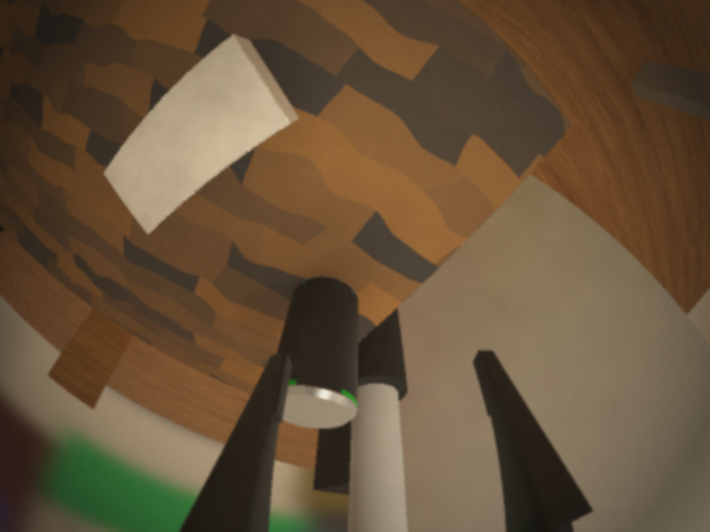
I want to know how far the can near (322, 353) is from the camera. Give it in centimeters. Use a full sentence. The scene depth at the can near (322, 353) is 18.6 cm.
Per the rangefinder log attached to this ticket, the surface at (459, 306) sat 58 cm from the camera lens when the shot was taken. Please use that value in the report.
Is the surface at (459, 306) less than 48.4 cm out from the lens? no
